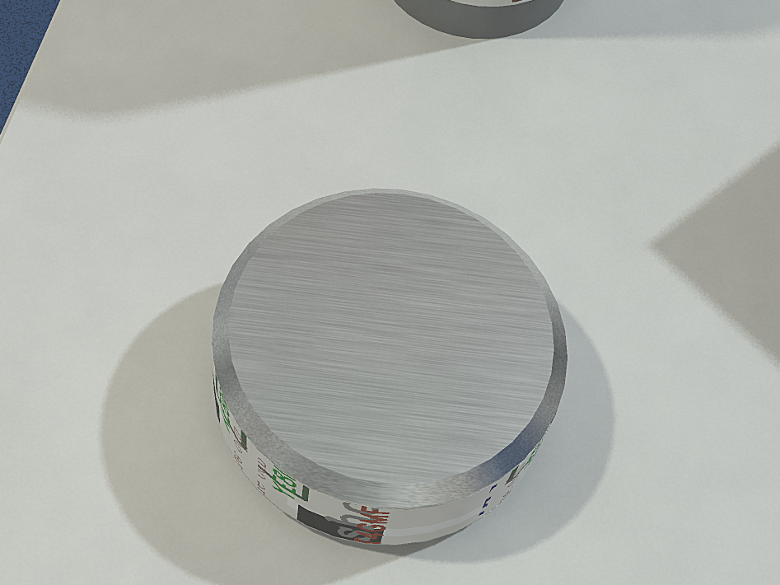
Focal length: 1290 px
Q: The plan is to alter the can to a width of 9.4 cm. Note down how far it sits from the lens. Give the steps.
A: Physical size: about 8.3 cm
Edges: (212, 367), (566, 367)
Size in the image = 566 - 212 = 354 px
Depth = focal length * physical size / size in the image = 1290 * 8.3 / 354 = 30.2 cm
